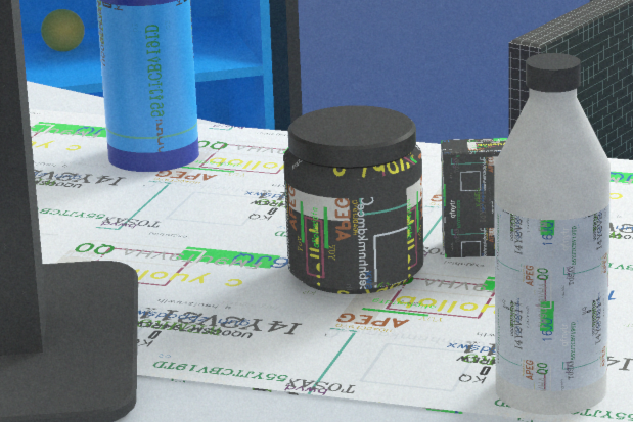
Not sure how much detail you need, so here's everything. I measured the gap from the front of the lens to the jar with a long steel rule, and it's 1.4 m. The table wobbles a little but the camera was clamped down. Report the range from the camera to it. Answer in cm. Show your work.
Distance from the camera = 140.0 cm (as stated)
Answer: 140.0 cm
